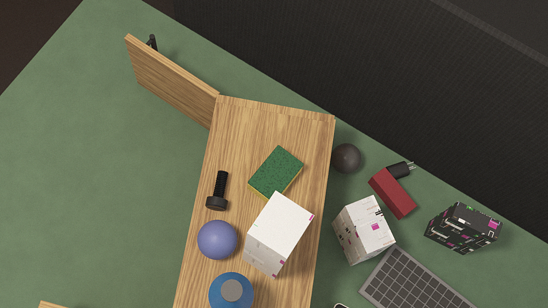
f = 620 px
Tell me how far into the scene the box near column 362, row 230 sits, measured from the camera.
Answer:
114.5 cm, roughly.
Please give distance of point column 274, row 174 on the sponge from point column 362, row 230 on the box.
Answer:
~20.7 cm
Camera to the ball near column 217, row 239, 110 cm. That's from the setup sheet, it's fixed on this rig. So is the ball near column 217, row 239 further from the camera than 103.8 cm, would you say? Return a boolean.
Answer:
True
